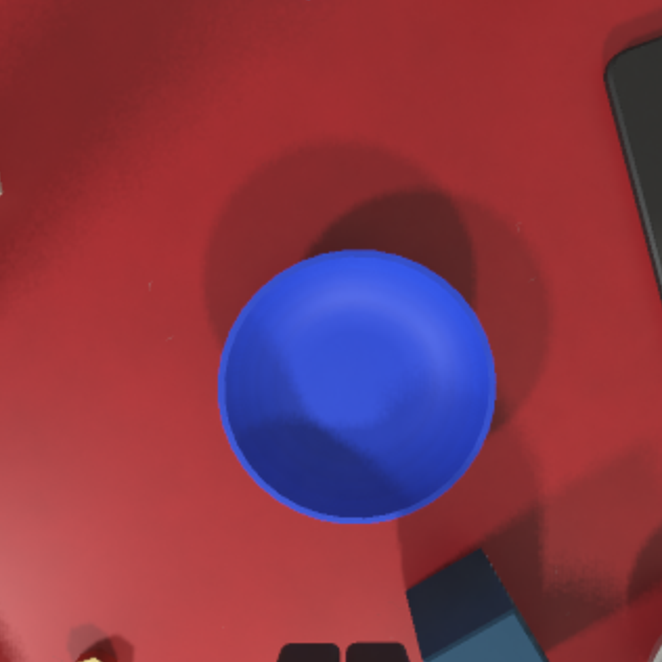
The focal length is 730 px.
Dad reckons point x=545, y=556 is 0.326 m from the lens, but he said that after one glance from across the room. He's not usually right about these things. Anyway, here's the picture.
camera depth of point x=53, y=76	0.34 m
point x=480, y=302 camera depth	0.35 m
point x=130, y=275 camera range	0.348 m
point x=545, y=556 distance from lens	0.362 m
